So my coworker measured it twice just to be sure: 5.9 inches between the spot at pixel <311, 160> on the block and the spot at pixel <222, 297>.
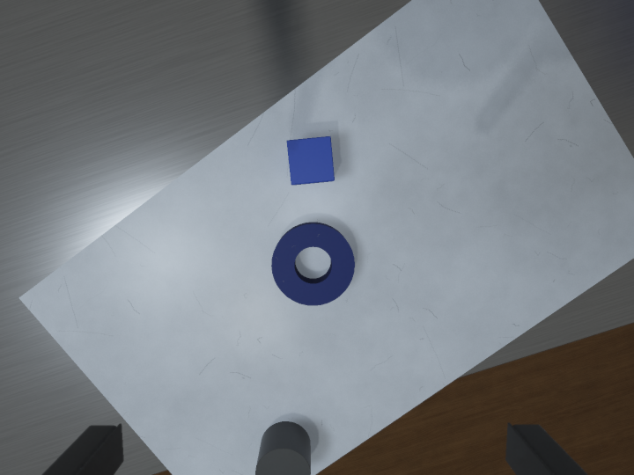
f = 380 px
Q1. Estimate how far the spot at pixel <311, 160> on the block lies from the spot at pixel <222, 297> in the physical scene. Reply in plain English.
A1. From what you told me, 5.9 inches.

